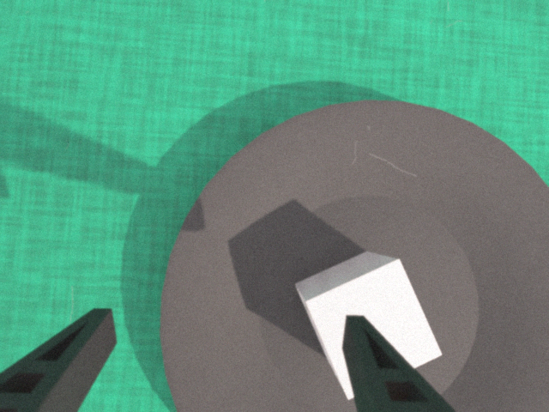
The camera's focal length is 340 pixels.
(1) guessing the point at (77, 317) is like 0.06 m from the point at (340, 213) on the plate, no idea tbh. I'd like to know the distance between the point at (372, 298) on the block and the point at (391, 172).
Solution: 0.062 m
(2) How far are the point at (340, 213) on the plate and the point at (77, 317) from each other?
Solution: 0.129 m
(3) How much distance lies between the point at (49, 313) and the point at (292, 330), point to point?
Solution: 0.11 m
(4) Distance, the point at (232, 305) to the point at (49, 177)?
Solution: 0.103 m
